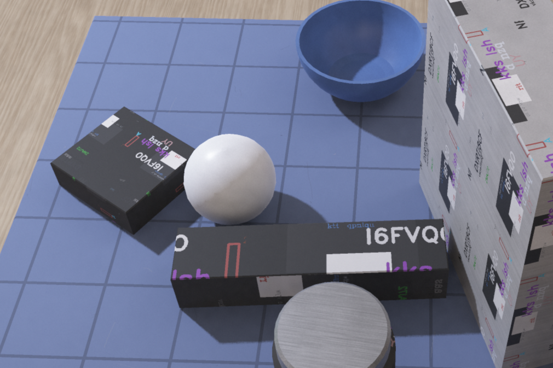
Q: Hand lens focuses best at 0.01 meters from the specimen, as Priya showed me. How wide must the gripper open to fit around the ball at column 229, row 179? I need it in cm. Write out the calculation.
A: Distance ≈ 62.1 cm
Edge pixels: (184, 179), (275, 179)
Apparent span = 275 - 184 = 91 px
Focal length ≈ 870 px
Real span = distance × apparent span / focal length = 62.1 × 91 / 870 = 6.5 cm
